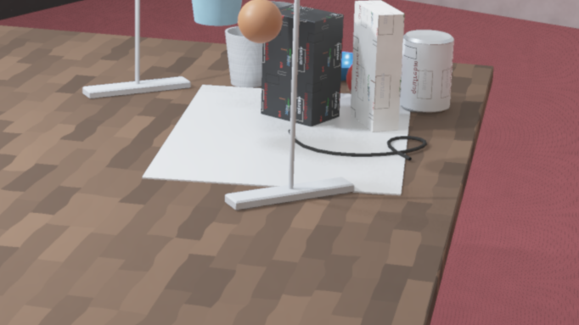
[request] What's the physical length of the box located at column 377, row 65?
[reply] 0.18 m
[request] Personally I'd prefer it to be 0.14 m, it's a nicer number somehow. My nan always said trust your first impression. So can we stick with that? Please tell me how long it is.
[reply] 0.18 m
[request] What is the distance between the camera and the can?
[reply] 2.04 m
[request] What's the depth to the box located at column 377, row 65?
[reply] 1.94 m
